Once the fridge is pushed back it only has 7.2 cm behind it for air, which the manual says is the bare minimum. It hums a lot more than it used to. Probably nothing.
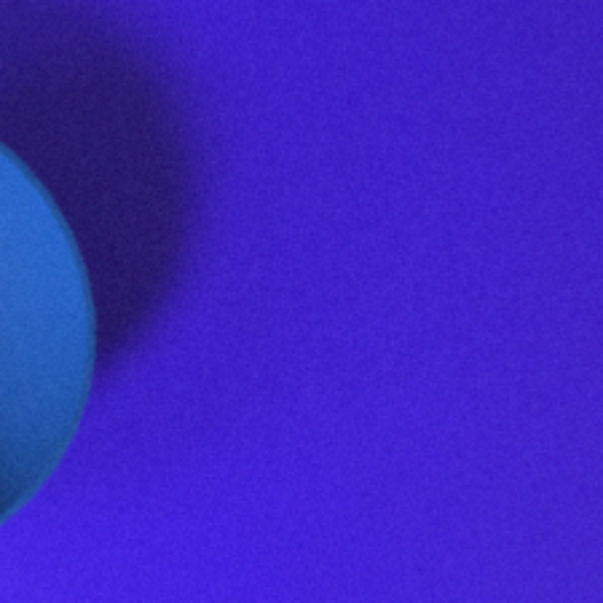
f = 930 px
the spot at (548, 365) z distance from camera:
45.9 cm
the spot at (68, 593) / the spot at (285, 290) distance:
16.4 cm
